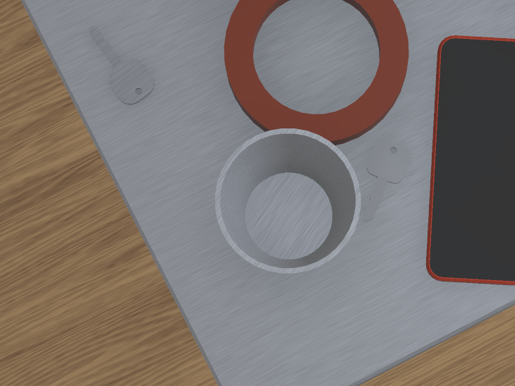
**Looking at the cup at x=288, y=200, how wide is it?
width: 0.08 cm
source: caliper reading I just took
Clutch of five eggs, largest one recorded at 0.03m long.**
0.08 cm can't be right. It looks like about 0.08m.

